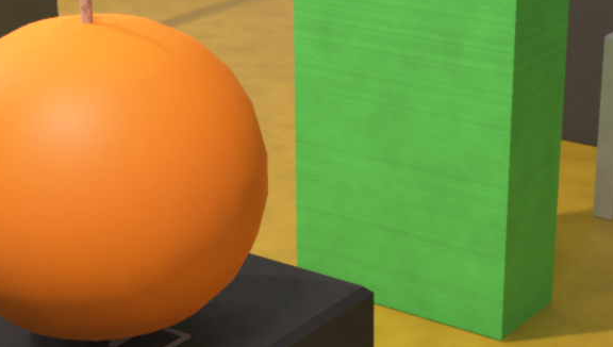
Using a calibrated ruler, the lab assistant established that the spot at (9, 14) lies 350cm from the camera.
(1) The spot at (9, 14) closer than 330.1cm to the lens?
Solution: no
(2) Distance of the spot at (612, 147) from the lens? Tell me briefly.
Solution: 261.1cm from the camera.
